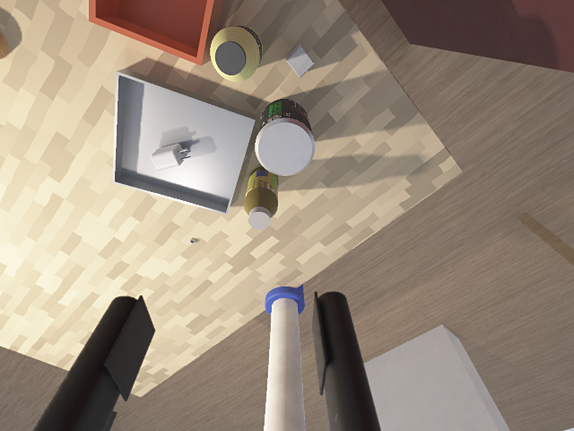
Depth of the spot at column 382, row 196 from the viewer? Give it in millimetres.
521

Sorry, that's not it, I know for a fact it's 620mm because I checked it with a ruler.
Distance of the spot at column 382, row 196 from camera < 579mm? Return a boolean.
false

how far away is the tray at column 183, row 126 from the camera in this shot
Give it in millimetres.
528

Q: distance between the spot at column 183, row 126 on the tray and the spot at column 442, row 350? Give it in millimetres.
2501

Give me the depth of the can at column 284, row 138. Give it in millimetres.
413

